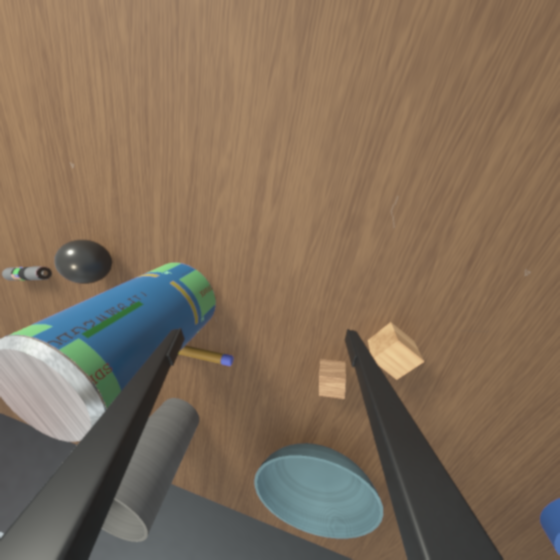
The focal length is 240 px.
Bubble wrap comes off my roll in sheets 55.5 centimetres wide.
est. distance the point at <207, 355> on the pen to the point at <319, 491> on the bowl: 21.5 centimetres
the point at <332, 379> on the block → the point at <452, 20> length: 23.4 centimetres
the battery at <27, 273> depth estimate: 24.3 centimetres
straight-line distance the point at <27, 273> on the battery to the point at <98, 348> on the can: 21.7 centimetres
